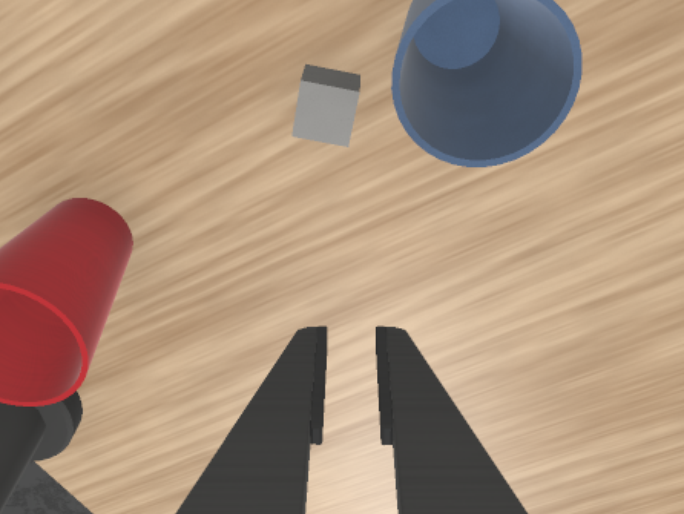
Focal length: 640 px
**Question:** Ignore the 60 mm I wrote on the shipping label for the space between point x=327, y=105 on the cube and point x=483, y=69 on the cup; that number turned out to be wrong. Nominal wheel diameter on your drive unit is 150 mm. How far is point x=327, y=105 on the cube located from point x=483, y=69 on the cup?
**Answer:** 77 mm.

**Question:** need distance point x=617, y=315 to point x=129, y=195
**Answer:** 305 mm.

